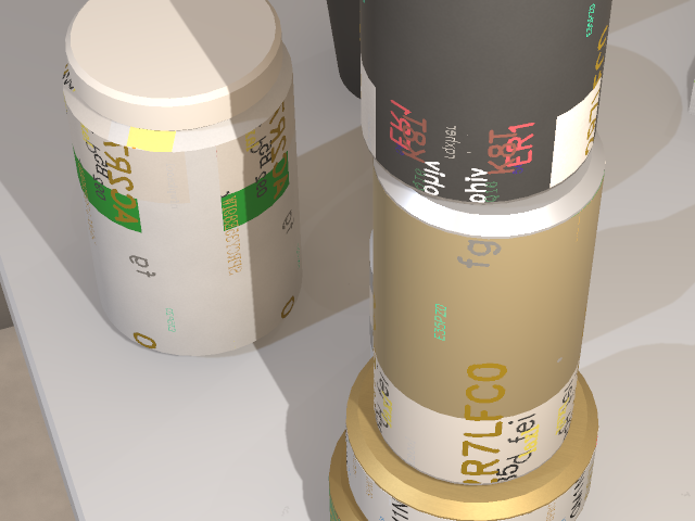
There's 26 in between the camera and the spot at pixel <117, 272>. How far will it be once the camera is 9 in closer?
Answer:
17 in
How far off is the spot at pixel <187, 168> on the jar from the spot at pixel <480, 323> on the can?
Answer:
6 in
